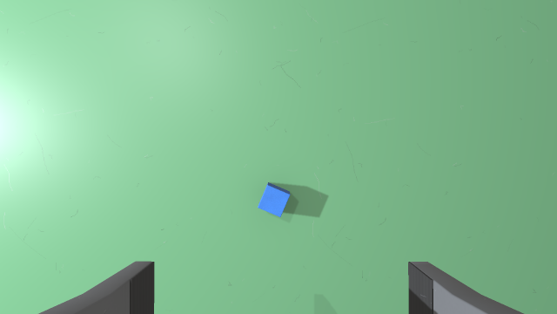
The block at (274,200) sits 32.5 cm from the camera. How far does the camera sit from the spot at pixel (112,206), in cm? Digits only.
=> 35.1
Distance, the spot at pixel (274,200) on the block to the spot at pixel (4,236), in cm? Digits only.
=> 31
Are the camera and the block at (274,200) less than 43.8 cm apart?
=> yes
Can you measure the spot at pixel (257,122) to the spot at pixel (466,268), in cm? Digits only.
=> 29.1
